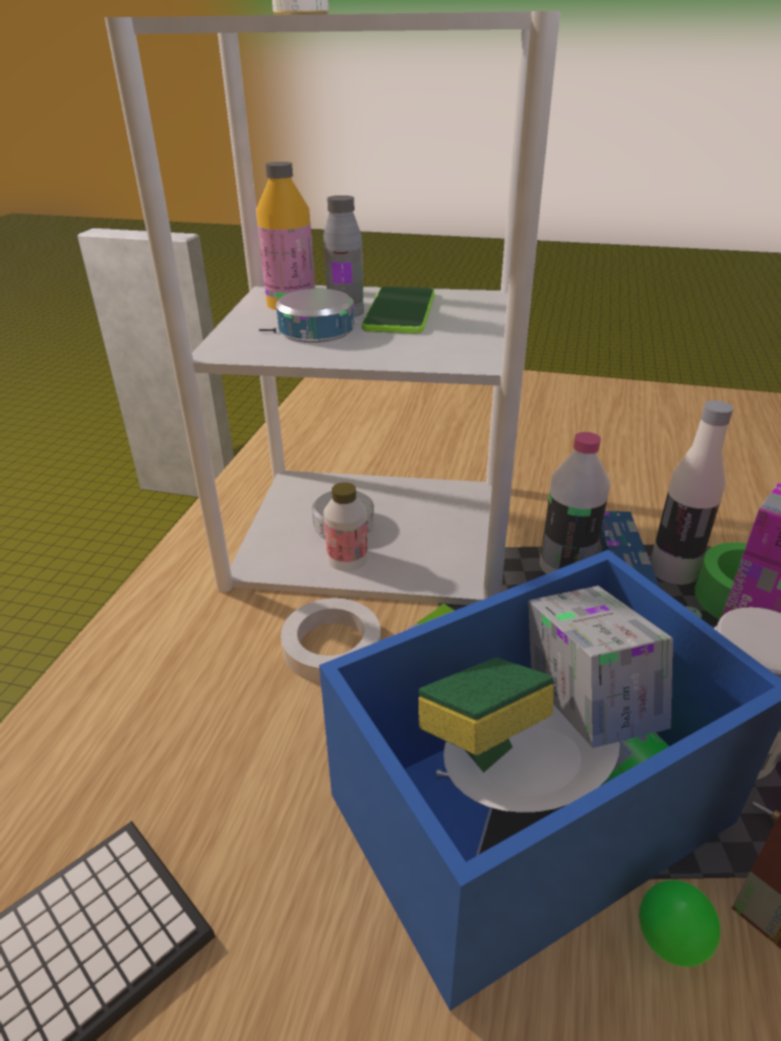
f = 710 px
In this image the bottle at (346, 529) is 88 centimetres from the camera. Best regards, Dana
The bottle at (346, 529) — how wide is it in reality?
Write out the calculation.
Distance from the camera = 88.0 cm (your figure)
Opposite edges: (324, 528), (366, 525)
Apparent span = √((366 − 324)² + (528 − 525)²) = 42 px
Actual span = distance from the camera × apparent span / focal length = 88.0 × 42 / 710 = 5.2 cm
